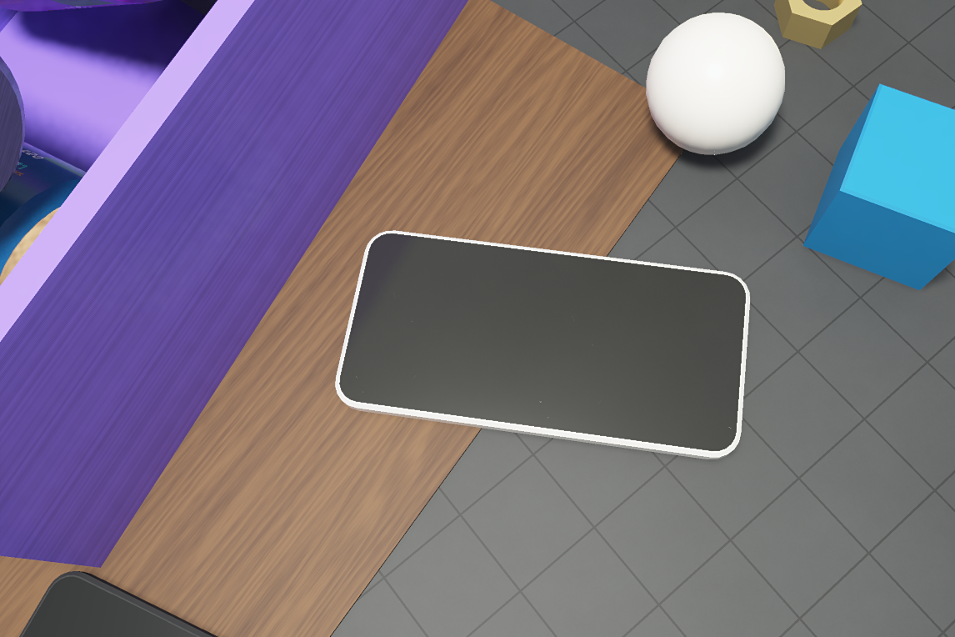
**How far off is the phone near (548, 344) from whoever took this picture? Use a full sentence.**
The distance from the camera to the phone near (548, 344) is 338 millimetres.

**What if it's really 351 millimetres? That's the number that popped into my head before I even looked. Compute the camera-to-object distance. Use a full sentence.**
The phone near (548, 344) is at a depth of 338 millimetres.

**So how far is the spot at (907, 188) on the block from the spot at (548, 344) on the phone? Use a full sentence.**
The vector from the spot at (907, 188) on the block to the spot at (548, 344) on the phone has a length of 147 millimetres.

